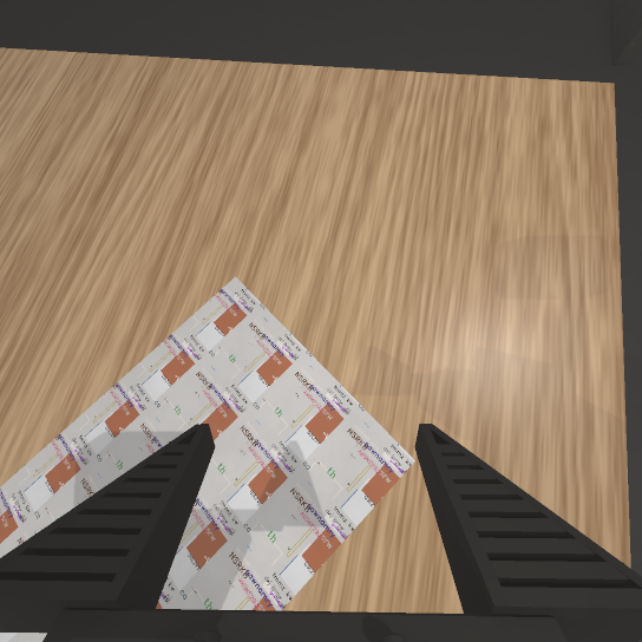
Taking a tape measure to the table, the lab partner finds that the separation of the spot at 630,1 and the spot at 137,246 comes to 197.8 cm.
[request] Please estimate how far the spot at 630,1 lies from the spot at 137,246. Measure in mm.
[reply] 1978mm.
